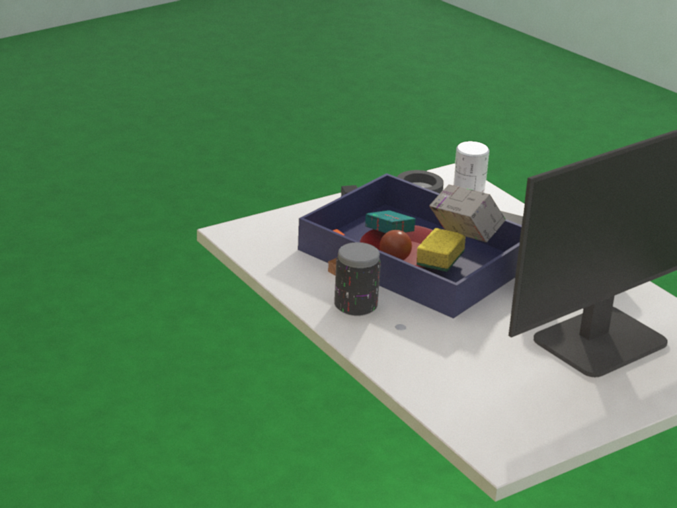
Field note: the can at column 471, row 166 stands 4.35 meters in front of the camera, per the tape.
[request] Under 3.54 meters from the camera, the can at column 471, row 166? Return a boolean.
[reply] false
